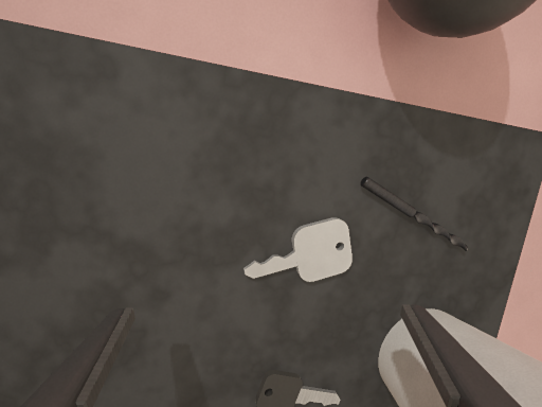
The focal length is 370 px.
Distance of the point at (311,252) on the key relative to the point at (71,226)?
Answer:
about 9.3 cm
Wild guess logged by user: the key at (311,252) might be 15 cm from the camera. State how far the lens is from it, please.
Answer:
about 15.4 cm
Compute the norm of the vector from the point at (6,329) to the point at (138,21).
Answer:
about 11.9 cm
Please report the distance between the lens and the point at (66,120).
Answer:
about 12.3 cm
